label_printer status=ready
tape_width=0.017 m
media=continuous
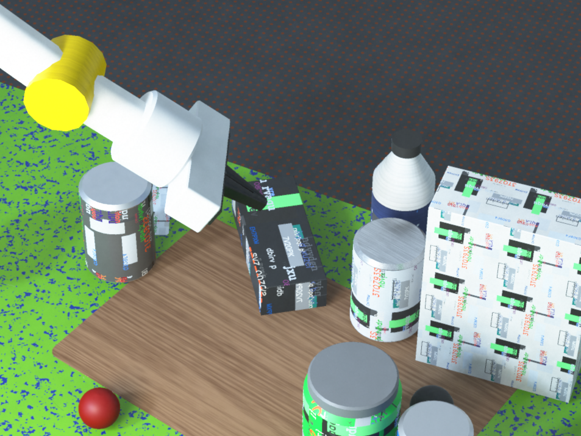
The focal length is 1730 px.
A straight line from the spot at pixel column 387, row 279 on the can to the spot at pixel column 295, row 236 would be 0.15 m long.
